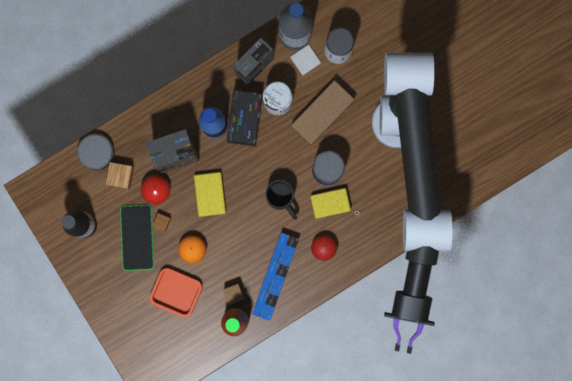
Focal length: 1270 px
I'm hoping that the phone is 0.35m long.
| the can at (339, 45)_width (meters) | 0.07 |
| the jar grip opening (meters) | 0.07 |
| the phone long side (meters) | 0.15 |
